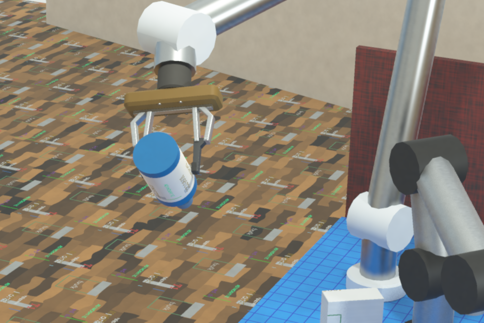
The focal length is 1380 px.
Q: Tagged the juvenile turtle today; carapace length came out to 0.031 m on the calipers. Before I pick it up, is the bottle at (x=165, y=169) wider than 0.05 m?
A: yes
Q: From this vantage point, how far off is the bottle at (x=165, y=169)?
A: 2.01 m
